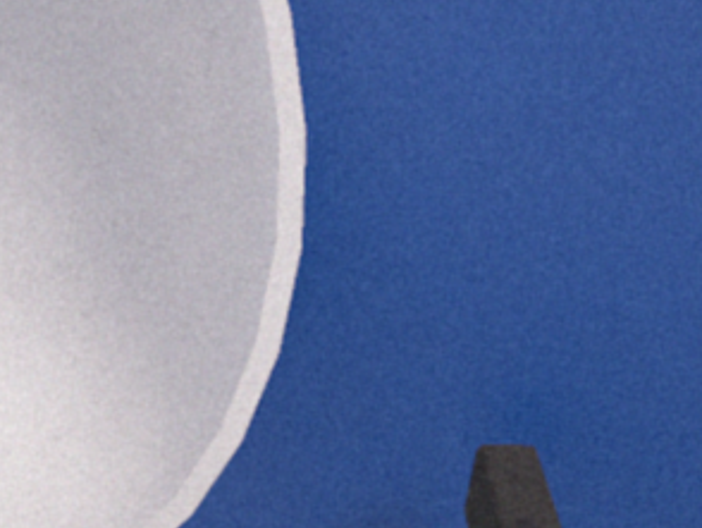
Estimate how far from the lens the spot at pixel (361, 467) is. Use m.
0.152

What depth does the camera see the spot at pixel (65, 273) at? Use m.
0.154

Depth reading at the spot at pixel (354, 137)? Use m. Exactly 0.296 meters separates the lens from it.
0.296

